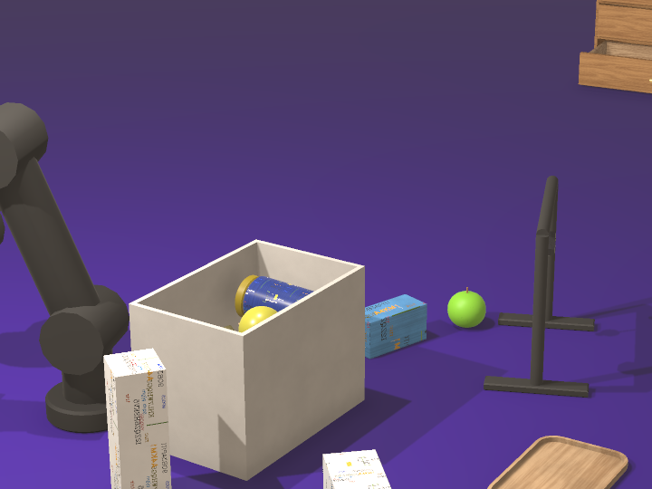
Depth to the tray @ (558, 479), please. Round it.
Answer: 2.3 metres
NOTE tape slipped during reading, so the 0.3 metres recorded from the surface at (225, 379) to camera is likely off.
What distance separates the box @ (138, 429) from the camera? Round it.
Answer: 2.2 metres
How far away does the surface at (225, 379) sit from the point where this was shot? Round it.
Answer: 2.3 metres
